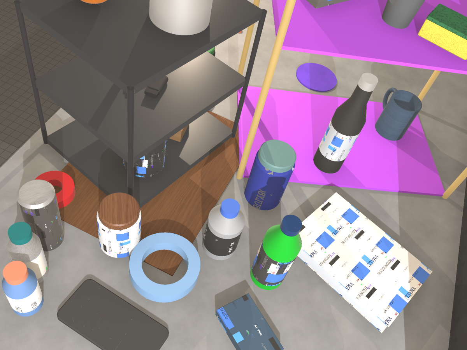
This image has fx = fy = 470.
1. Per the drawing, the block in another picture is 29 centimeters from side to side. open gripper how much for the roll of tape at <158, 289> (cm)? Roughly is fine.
11 centimeters.
